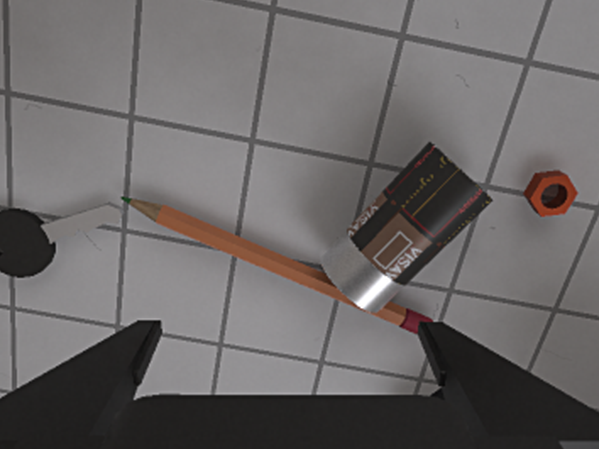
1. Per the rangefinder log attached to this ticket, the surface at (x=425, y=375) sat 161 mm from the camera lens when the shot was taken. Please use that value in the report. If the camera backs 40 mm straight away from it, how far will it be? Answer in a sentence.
It works out to 201 mm.
